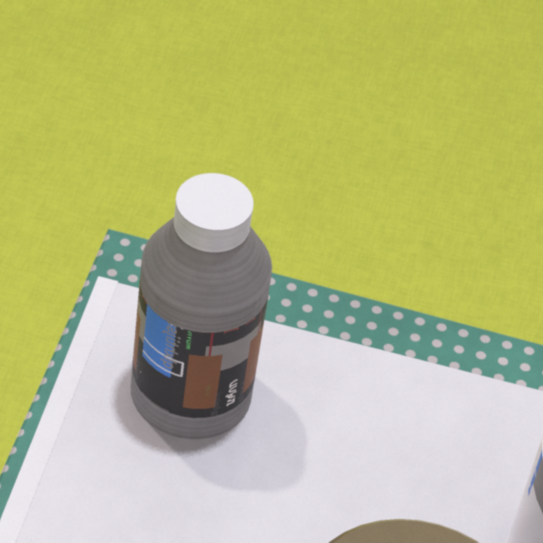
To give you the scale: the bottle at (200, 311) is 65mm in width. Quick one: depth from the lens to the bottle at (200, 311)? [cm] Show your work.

Physical size ≈ 6.5 cm (given)
Edge pixels: (138, 298), (264, 314)
Size in pixels = sqrt((264 - 138)^2 + (314 - 298)^2) = 127 px
Focal length ≈ 2030 px
Depth = focal length * physical size / size in pixels = 2030 * 6.5 / 127 = 103.9 cm
